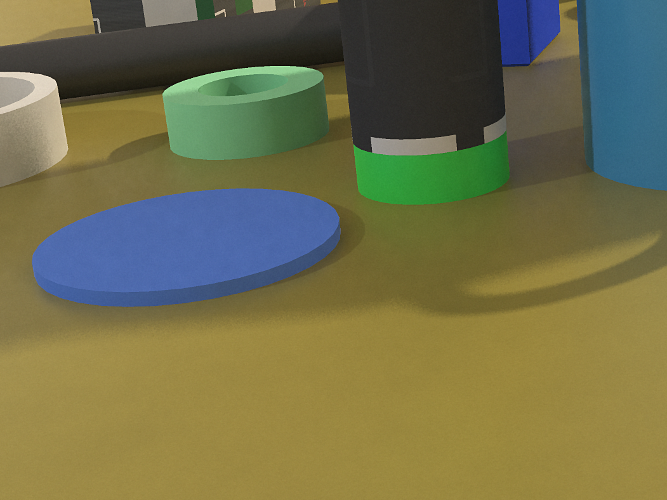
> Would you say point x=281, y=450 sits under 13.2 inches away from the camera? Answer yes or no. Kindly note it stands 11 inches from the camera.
Yes
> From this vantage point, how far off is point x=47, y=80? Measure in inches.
20.5 inches
